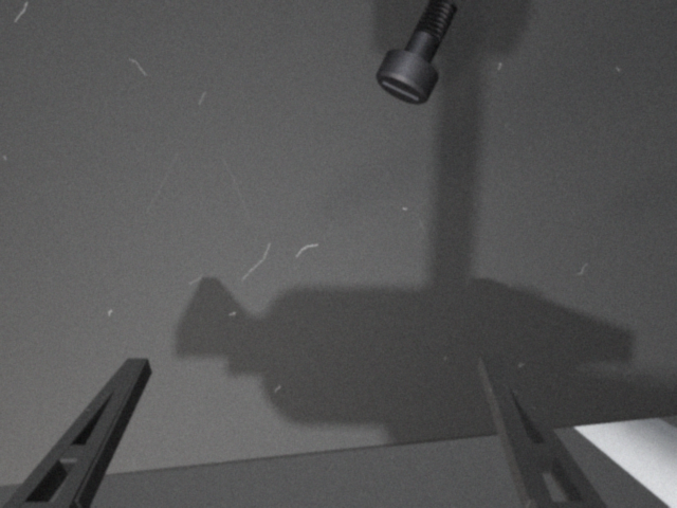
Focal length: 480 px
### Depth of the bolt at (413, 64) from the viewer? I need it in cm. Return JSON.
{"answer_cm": 14.6}

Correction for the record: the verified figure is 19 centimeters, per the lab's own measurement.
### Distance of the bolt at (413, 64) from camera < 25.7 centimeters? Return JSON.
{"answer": true}

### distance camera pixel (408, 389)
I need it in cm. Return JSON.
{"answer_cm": 21.5}

